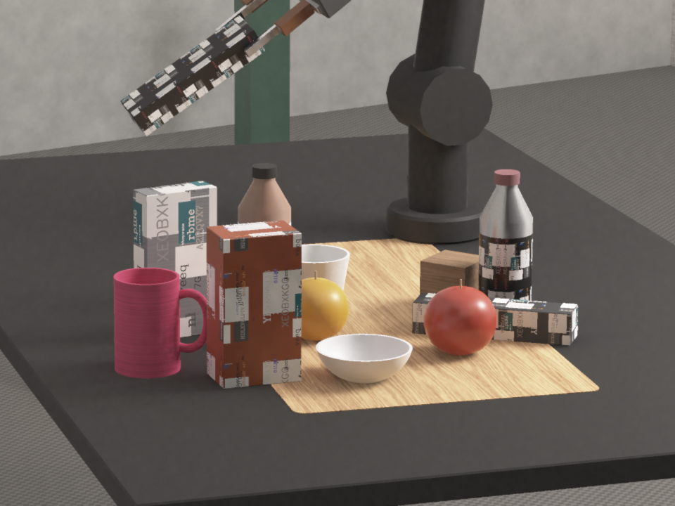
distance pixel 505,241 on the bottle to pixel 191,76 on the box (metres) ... 0.49
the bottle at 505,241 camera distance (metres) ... 3.79
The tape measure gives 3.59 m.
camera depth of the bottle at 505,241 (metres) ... 3.59
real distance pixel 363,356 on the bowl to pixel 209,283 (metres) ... 0.19
